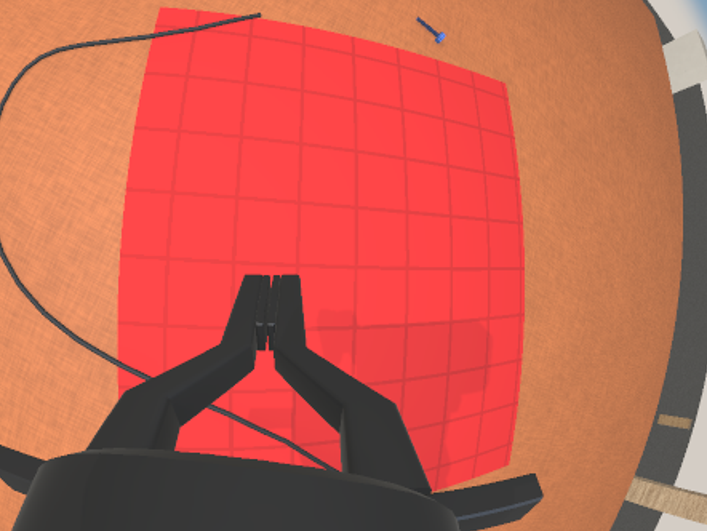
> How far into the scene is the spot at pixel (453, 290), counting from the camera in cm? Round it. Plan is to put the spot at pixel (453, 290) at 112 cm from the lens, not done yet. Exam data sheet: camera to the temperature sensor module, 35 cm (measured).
25 cm.
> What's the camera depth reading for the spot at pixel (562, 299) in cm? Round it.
30 cm.
